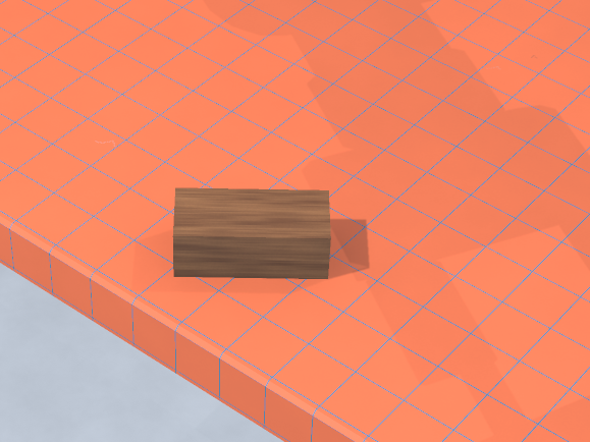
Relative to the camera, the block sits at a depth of 72 centimeters.
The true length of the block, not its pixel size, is 7 centimeters.
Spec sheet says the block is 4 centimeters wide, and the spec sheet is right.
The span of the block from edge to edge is 4 centimeters.
